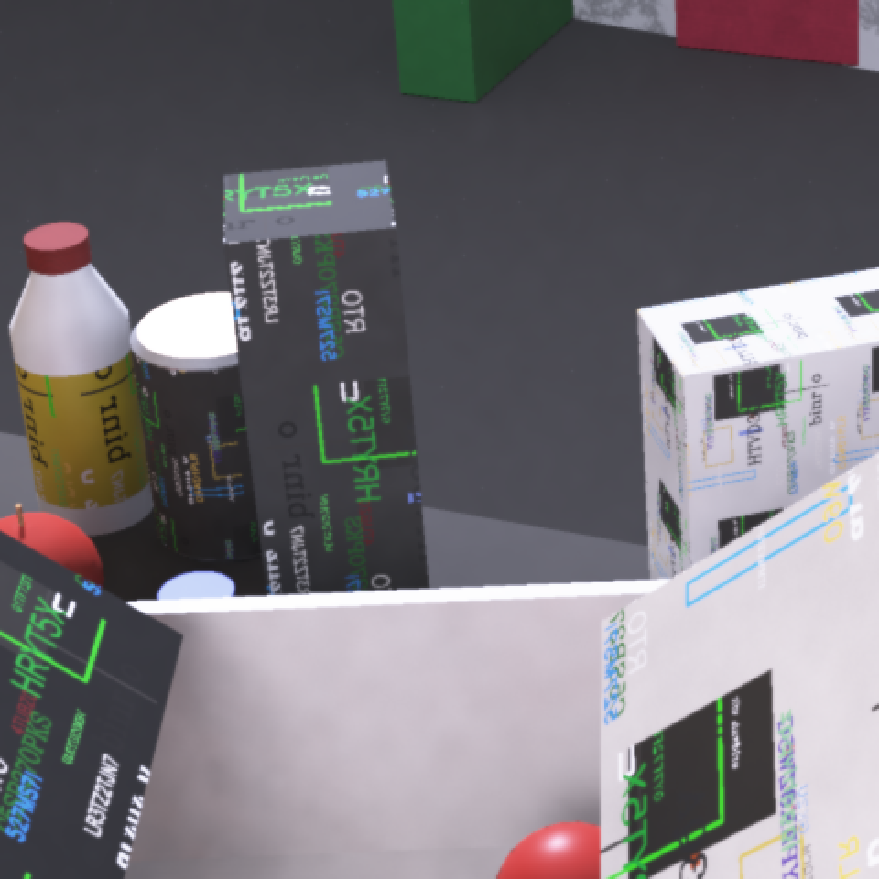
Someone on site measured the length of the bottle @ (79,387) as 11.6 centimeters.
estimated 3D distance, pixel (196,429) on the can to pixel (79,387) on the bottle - 5.3 centimeters
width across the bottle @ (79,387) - 4.1 centimeters
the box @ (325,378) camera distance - 90.5 centimeters
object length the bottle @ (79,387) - 11.6 centimeters
